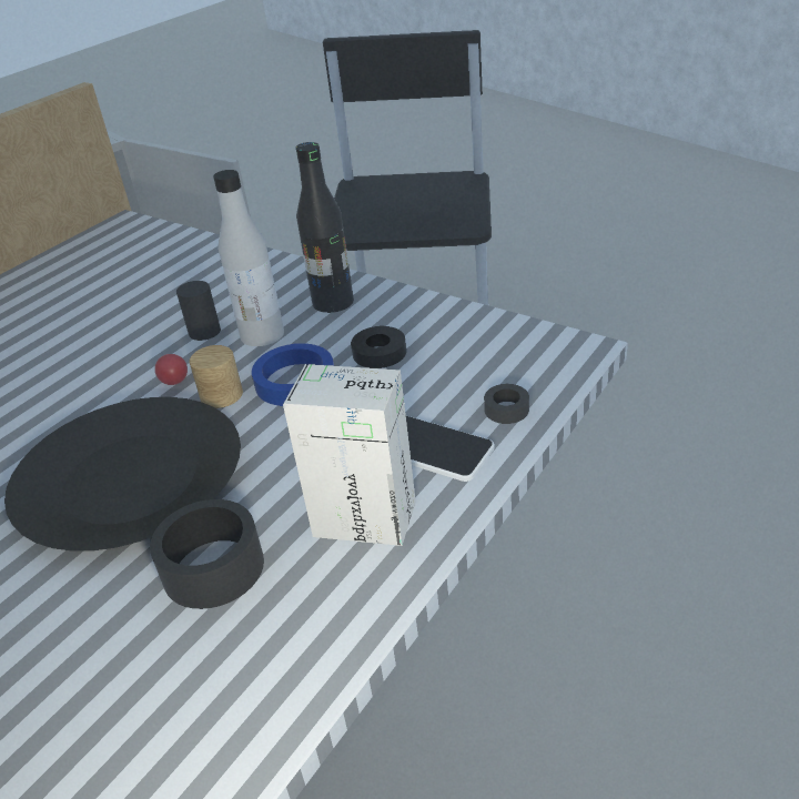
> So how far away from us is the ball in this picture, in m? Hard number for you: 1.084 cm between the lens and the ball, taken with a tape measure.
That 1.084 cm doesn't fit this picture. I'd estimate 1.084m.
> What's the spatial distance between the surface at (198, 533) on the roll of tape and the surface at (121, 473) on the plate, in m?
0.162m
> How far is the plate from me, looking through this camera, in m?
0.973m
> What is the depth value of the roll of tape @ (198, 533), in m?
0.873m
